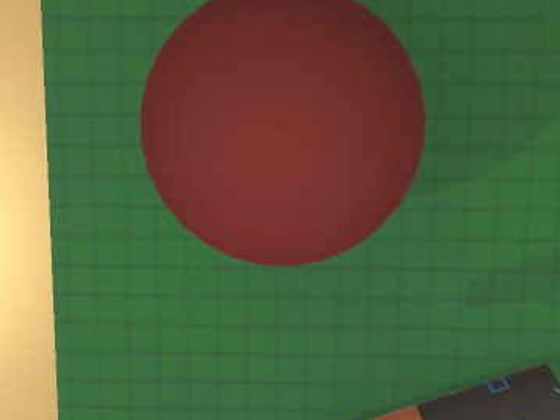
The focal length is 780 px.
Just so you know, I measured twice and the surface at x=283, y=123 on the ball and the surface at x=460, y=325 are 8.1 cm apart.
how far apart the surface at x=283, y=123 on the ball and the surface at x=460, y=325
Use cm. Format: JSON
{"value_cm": 8.1}
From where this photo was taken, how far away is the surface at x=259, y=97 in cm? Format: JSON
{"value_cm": 11.6}
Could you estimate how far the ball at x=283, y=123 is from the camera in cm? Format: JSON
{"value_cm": 11.6}
